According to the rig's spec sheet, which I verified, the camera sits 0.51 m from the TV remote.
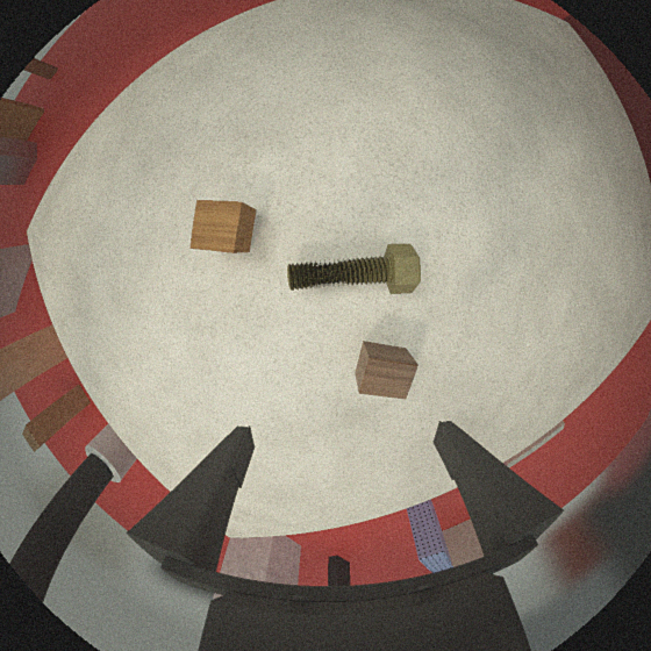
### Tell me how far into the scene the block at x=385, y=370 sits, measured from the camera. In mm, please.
168

